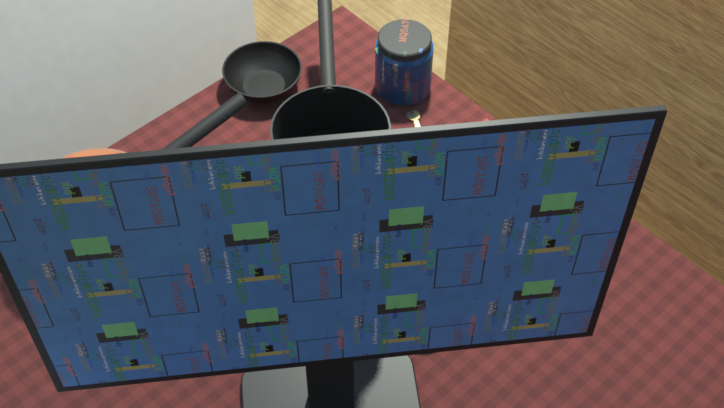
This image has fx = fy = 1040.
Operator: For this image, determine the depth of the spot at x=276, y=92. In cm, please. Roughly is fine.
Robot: About 163cm
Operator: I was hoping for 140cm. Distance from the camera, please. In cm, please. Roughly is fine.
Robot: About 163cm
